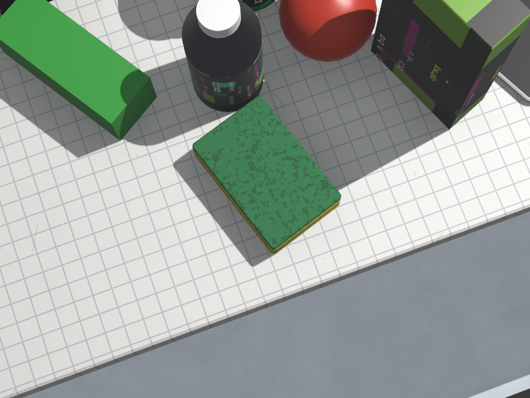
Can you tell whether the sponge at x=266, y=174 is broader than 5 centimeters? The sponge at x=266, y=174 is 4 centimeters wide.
Nope.
